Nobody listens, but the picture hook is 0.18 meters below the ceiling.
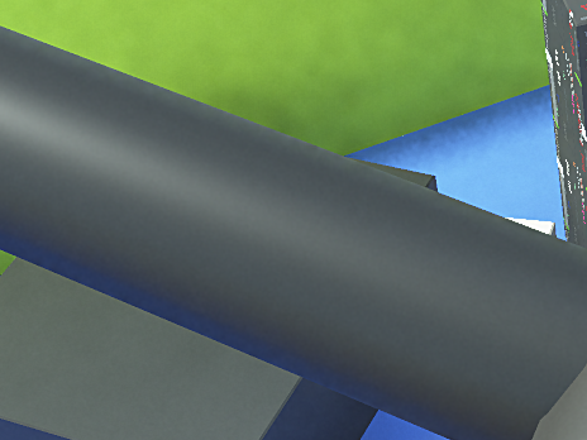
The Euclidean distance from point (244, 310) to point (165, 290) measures 0.019 meters.
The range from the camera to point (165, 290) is 0.429 meters.
